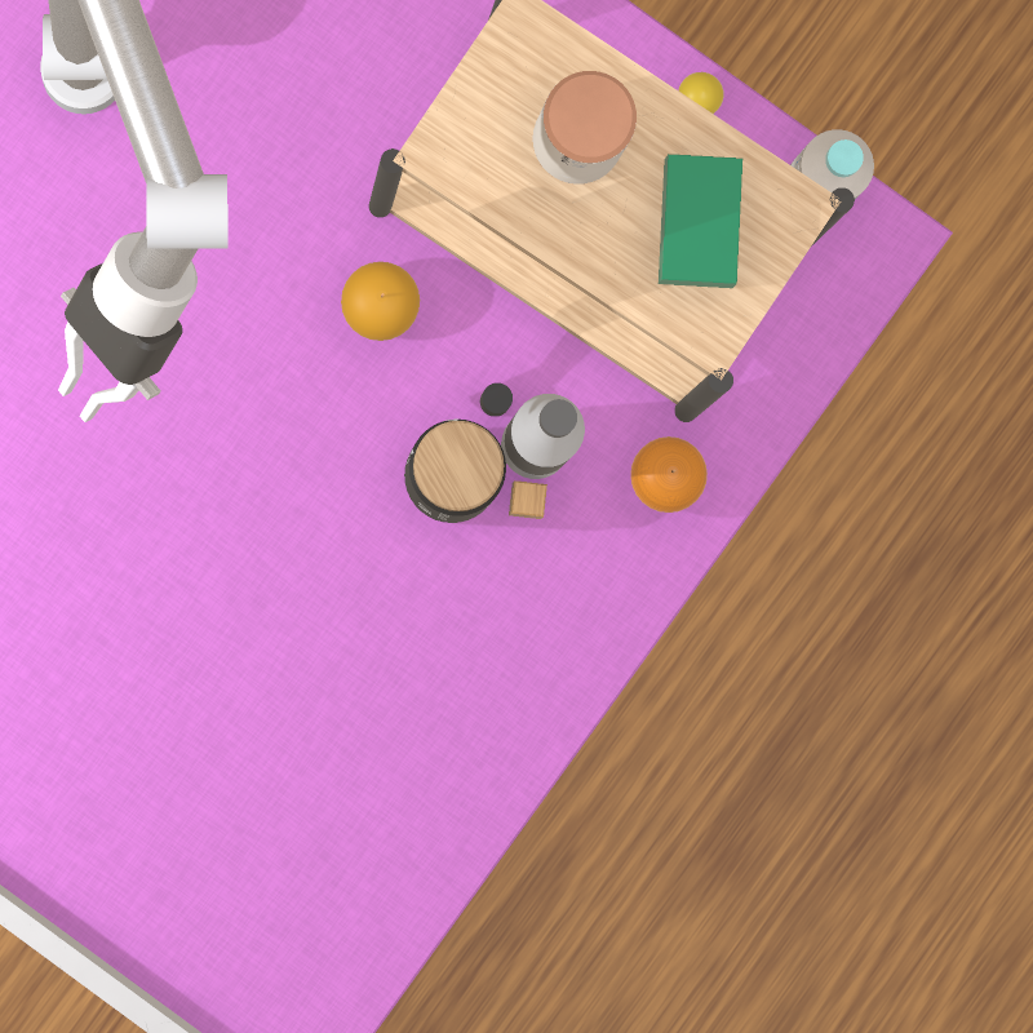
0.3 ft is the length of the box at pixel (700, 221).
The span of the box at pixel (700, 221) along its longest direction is 0.3 ft.
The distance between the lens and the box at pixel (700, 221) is 8.9 ft.
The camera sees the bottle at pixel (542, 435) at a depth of 9.1 ft.
